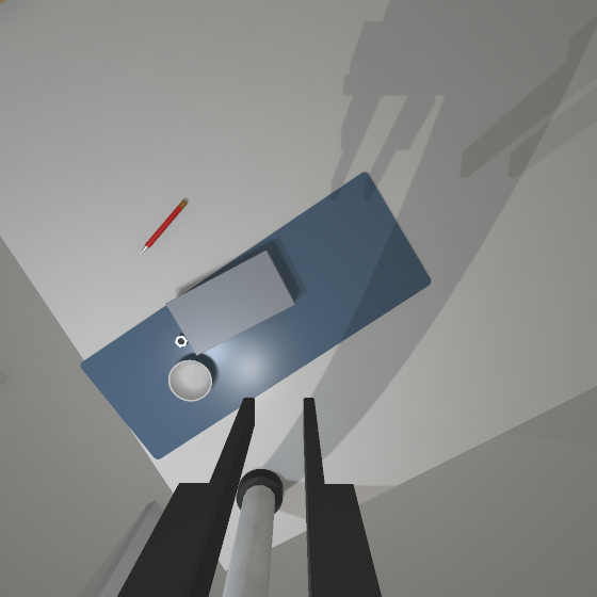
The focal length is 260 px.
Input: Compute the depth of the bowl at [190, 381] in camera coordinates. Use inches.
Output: 18.7 inches
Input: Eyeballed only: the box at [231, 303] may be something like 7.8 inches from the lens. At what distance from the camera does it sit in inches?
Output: 16.8 inches
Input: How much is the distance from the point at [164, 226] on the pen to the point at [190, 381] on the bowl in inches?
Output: 11.1 inches
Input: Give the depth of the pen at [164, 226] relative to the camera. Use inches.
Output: 17.3 inches
